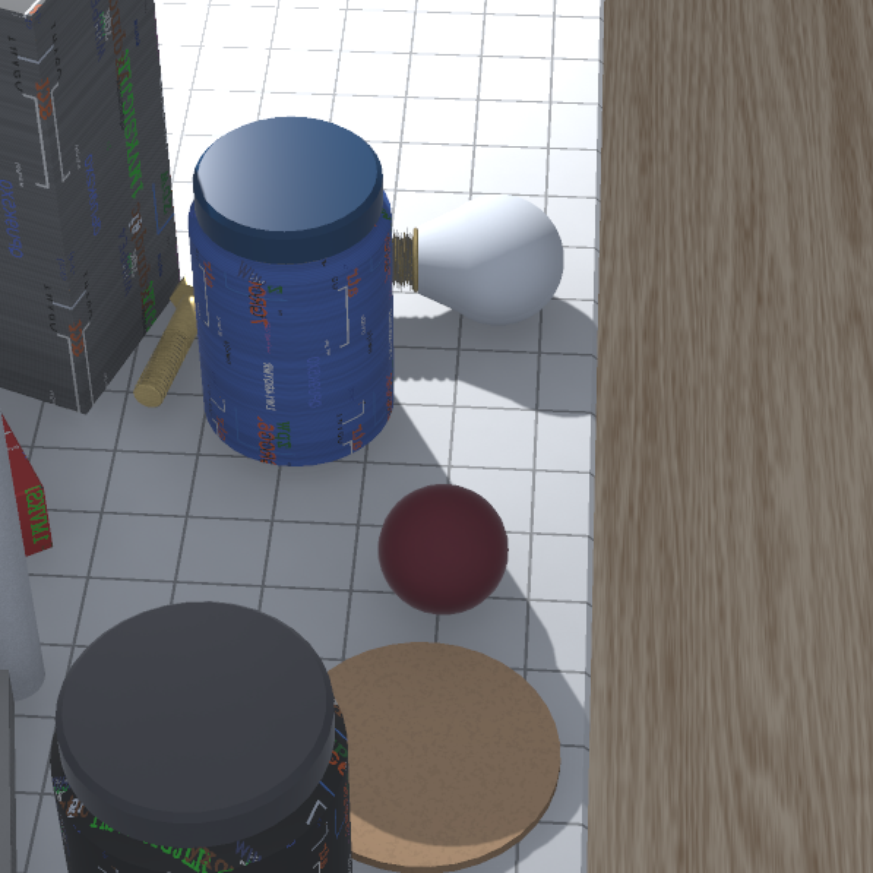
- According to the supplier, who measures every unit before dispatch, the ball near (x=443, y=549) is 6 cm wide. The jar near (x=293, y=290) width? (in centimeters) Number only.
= 9.5
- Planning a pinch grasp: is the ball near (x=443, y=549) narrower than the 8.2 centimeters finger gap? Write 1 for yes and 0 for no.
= 1
